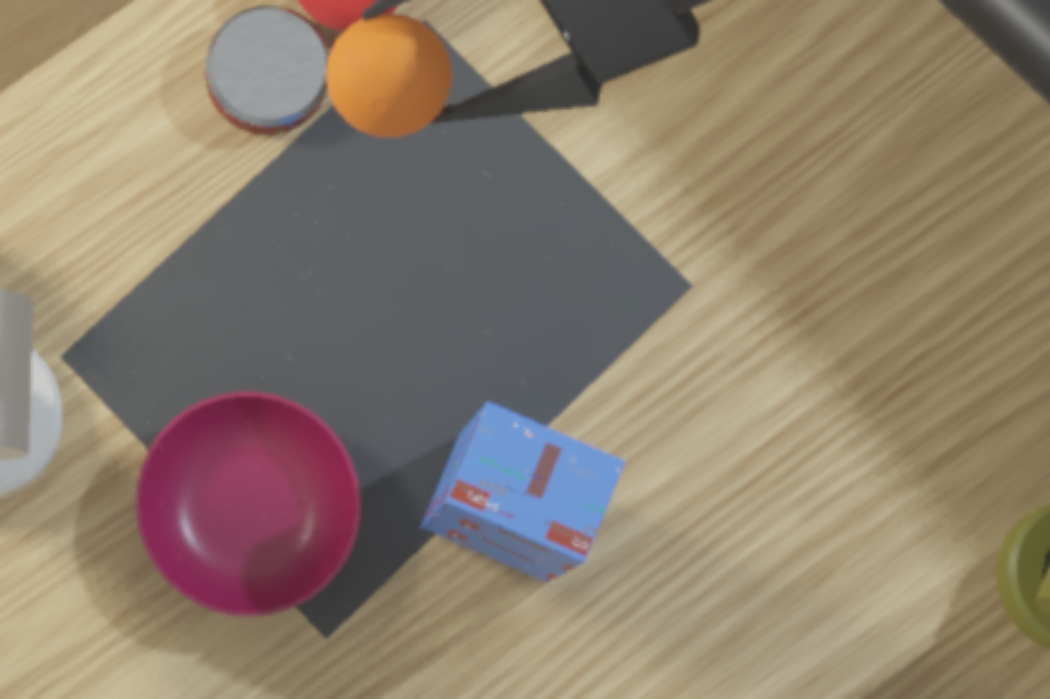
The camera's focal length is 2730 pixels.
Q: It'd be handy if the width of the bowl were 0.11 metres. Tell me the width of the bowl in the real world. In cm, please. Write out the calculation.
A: Distance from the camera ≈ 178.3 cm
Edges: (136, 504), (359, 504)
Span in the image = 359 - 136 = 223 px
Physical span = distance from the camera * span in the image / focal length = 178.3 * 223 / 2730 = 14.6 cm
